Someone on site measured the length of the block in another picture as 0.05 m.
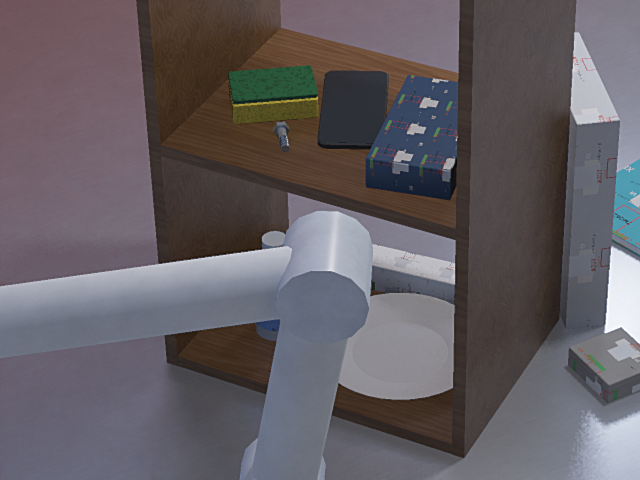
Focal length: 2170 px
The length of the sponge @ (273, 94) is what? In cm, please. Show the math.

Depth ~ 242.7 cm
Endpoints: (230, 98), (317, 91)
Span in the image = sqrt((317 - 230)**2 + (98 - 91)**2) = 87 px
True span = depth * span in the image / focal length = 242.7 * 87 / 2170 = 9.7 cm
